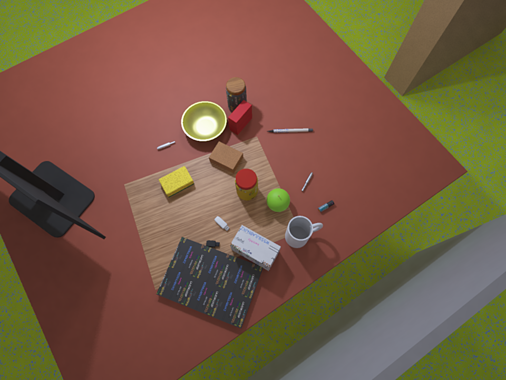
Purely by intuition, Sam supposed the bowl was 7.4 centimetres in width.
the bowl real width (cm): 14.1
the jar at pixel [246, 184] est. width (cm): 6.1
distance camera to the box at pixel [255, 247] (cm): 96.5
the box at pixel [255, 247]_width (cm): 7
